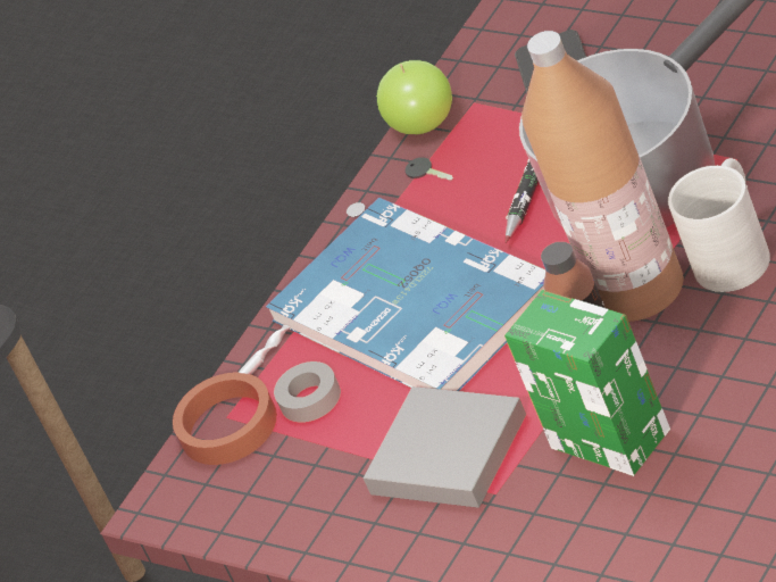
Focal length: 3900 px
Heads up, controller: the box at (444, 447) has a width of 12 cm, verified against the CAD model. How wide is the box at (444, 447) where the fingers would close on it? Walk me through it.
Actual size: about 12.0 cm, as given
There's nothing to calculate: the width is 12.0 cm.
